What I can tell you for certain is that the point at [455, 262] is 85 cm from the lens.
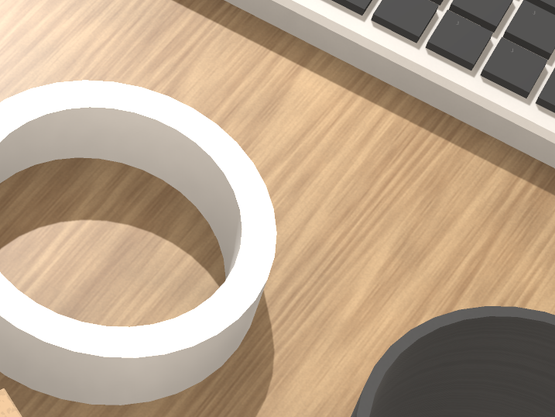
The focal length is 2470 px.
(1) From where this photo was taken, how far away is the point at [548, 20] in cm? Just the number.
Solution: 90.1
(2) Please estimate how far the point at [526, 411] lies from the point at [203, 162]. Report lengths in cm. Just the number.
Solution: 15.6
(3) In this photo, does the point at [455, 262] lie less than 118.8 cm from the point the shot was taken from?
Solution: Yep
